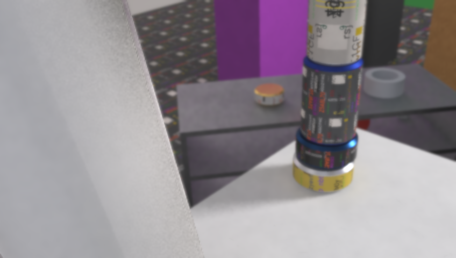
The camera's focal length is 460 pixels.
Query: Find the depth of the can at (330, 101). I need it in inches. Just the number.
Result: 22.6
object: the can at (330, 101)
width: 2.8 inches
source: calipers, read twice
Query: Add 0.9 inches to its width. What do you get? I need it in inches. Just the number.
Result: 3.7
